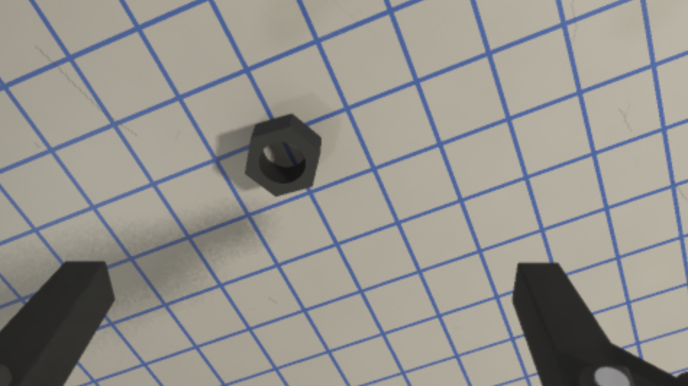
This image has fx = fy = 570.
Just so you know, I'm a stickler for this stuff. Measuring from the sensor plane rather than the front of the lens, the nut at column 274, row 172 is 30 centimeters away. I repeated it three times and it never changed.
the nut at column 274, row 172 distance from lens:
30 centimeters
